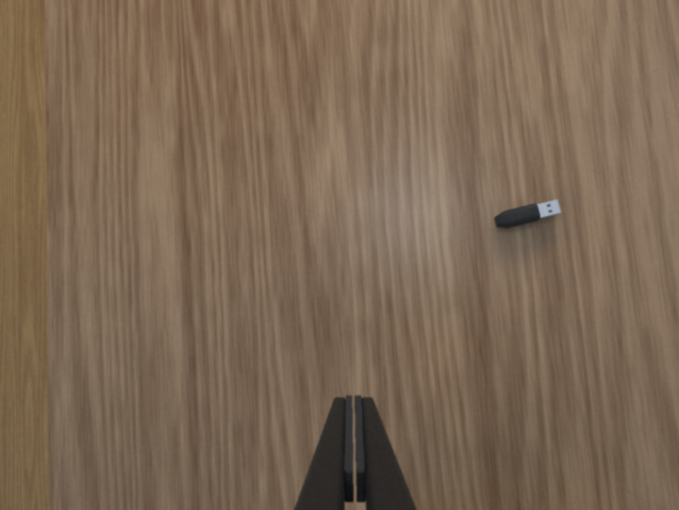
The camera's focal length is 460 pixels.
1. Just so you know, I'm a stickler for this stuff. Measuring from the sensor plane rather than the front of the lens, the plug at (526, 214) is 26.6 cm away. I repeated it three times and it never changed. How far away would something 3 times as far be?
79.8 cm.
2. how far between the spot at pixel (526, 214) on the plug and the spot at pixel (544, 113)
6.7 cm.
